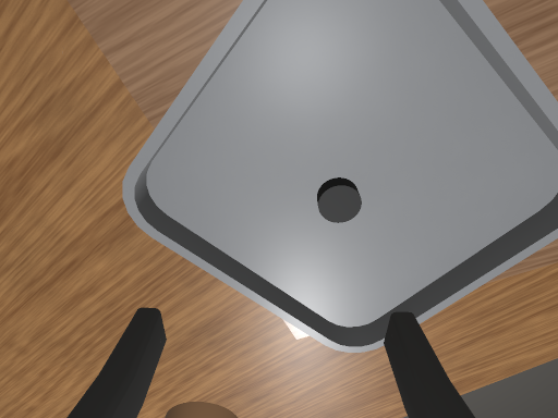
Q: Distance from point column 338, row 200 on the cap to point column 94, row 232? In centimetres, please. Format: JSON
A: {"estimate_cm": 19}
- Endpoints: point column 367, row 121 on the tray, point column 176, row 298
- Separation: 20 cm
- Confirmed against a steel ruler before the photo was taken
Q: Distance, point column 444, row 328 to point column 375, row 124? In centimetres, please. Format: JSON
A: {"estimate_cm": 19.3}
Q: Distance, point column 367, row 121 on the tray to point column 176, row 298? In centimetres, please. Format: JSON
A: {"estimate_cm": 20}
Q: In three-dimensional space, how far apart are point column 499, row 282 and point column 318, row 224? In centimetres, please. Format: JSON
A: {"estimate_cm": 15.1}
